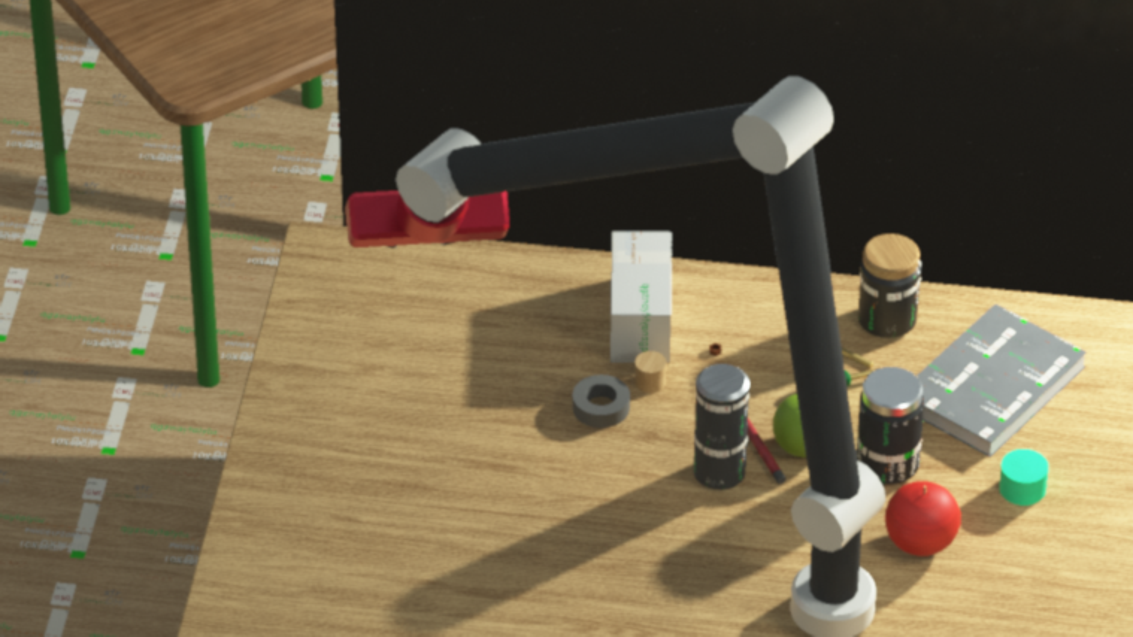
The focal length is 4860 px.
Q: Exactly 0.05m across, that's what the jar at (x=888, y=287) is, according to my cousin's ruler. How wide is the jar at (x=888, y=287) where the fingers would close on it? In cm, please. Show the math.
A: Actual span ≈ 5.0 cm (from the question)
Answer: 5.0 cm
